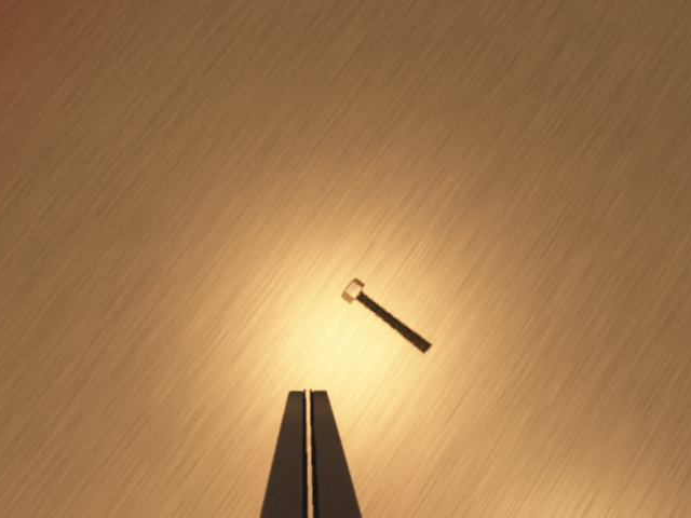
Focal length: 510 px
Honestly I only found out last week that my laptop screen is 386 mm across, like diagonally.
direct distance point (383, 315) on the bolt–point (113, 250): 125 mm
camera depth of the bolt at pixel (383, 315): 217 mm
